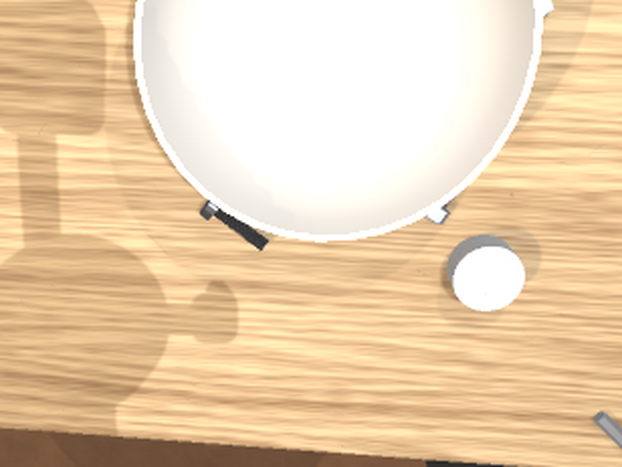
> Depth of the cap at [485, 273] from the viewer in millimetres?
426 millimetres.
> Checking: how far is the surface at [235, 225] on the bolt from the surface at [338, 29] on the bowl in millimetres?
109 millimetres.
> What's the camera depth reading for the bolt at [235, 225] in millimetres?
425 millimetres.
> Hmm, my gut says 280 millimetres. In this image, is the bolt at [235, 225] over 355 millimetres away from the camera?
Yes.
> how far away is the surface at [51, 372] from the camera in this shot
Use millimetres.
462 millimetres.
